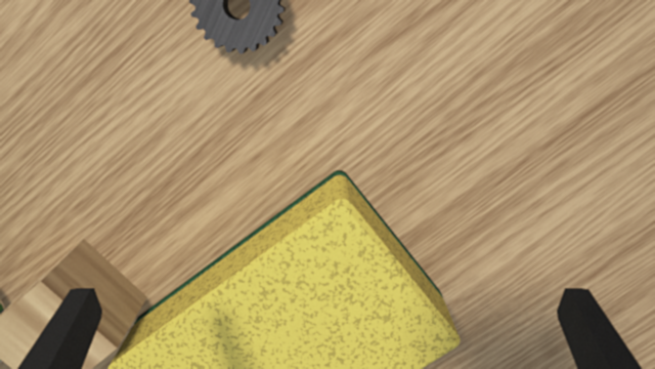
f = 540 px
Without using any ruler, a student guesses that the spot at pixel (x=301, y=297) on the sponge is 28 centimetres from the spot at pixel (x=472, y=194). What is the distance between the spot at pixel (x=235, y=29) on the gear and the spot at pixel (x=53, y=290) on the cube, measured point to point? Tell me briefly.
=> About 11.1 centimetres, straight-line.
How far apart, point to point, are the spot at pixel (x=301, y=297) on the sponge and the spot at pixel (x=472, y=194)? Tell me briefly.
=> Somewhere around 8.1 centimetres.
